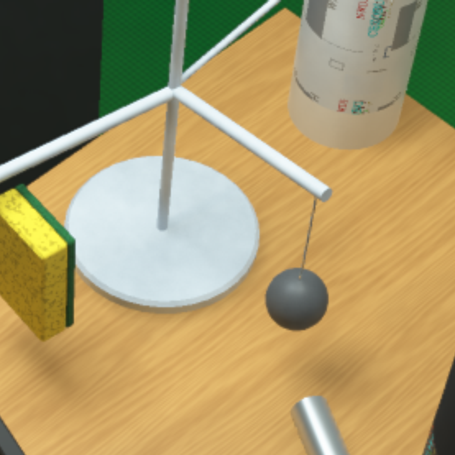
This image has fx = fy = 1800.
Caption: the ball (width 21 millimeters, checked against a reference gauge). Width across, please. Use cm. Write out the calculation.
Actual span = 2.1 cm (from the question)
No estimate is needed, so the answer is 2.1 cm.
